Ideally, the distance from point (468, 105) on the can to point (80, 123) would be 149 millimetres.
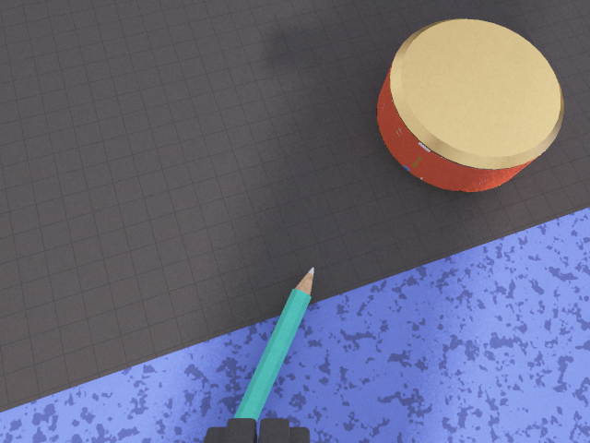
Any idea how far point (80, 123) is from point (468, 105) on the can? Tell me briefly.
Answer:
My estimate is 192 millimetres.
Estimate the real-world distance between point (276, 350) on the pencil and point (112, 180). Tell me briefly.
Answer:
Estimated: 115 millimetres.
